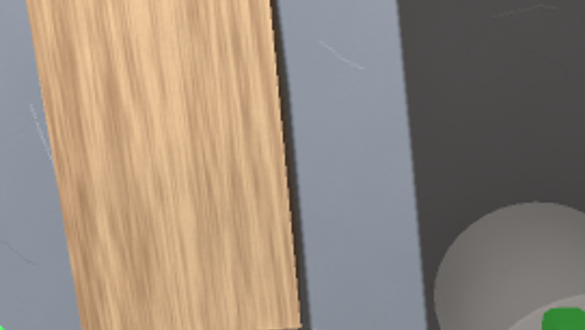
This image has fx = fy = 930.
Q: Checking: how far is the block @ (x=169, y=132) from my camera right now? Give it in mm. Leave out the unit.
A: 176
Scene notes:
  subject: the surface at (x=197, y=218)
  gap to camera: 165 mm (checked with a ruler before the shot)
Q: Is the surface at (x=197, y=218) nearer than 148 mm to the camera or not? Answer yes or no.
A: no
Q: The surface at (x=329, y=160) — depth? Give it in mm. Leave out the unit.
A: 193
